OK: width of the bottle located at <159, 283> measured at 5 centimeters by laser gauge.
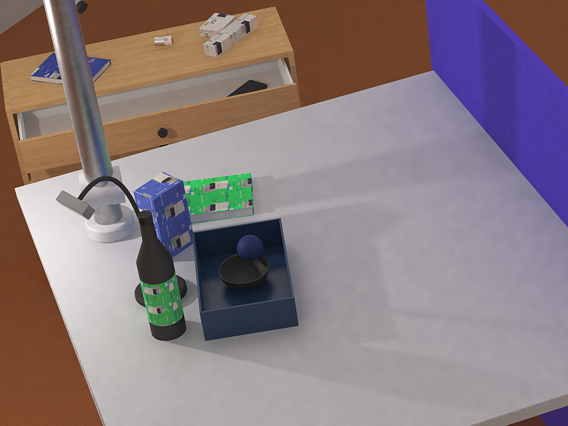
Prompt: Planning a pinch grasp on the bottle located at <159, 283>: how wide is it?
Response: 5 centimeters.

